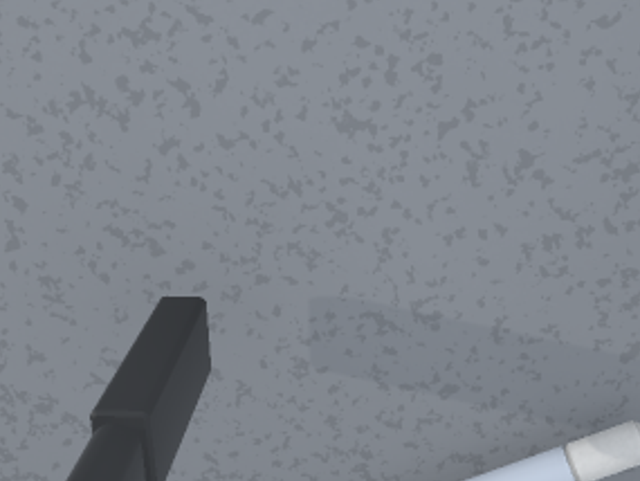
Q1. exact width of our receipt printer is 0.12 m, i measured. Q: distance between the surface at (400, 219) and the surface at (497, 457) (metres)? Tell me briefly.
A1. They're about 0.05 metres apart.

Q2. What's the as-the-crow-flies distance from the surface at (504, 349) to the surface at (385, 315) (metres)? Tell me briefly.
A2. It's about 0.022 metres.

